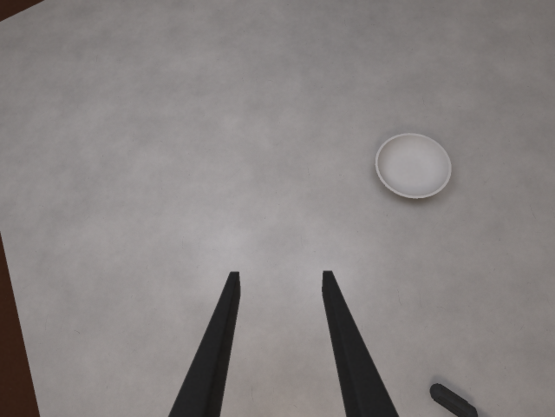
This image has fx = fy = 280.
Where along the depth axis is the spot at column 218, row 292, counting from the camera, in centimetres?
34.8 cm.
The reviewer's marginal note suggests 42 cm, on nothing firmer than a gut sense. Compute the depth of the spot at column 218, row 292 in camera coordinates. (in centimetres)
34.8 cm.
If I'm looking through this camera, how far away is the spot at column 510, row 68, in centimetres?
40.9 cm.
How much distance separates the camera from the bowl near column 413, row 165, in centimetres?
37.2 cm.
